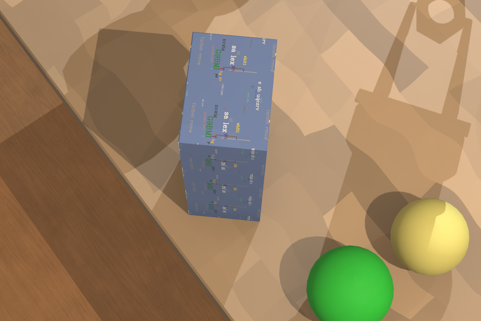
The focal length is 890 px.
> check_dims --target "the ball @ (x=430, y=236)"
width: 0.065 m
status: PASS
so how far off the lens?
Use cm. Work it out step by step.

True size ~ 6.5 cm (as stated)
Edges: (391, 236), (469, 236)
Apparent size = 469 - 391 = 78 px
Distance from the camera = focal length * true size / apparent size = 890 * 6.5 / 78 = 74.2 cm
